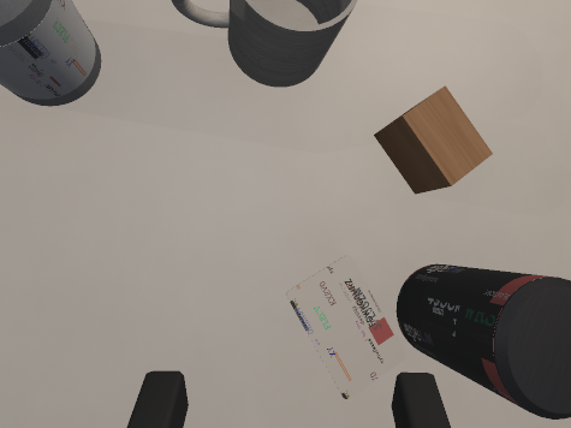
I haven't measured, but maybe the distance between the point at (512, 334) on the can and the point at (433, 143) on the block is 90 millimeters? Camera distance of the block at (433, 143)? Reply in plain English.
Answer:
The camera depth at the block at (433, 143) is 277 millimeters.
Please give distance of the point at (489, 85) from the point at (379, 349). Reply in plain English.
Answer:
Measured in 3D, the distance from the point at (489, 85) to the point at (379, 349) is 226 millimeters.
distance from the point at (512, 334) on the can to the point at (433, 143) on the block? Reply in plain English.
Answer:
Taking depth into account, the point at (512, 334) on the can and the point at (433, 143) on the block are 126 millimeters apart.
